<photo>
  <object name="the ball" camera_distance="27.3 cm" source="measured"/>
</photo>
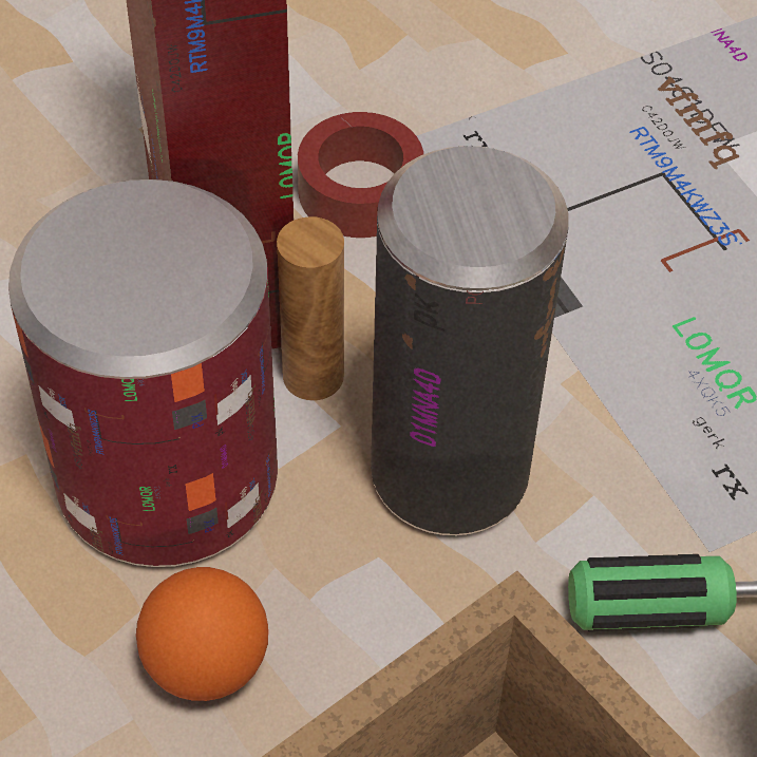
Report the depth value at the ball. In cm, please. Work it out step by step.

Distance from the camera = 27.3 cm (from the question)
No estimate is needed, so the answer is 27.3 cm.
